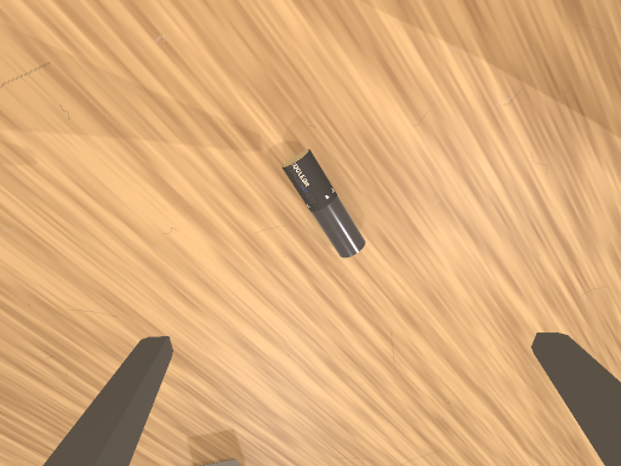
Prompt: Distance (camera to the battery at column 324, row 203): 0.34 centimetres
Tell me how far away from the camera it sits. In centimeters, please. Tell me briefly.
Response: I think there's been a mix-up: it looks like 18.7 centimetres, not 0.34 centimetres.

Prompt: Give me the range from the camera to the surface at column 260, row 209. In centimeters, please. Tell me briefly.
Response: 20.4 centimetres.

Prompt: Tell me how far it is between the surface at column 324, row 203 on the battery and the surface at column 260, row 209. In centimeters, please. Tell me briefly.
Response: I get 4.2 centimetres.

